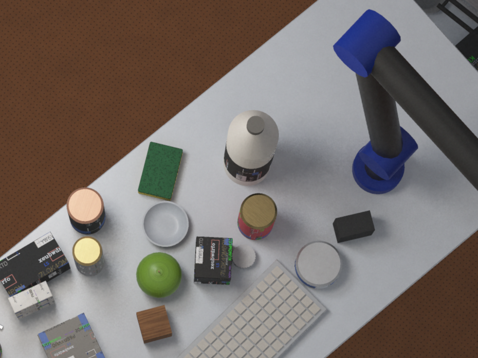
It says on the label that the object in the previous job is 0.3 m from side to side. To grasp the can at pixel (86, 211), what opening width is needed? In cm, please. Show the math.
Distance ~ 323.3 cm
Opposite edges: (69, 215), (103, 206)
Apparent span = sqrt((103 - 69)**2 + (215 - 206)**2) = 35 px
Focal length ~ 1830 px
True span = distance * apparent span / focal length = 323.3 * 35 / 1830 = 6.2 cm
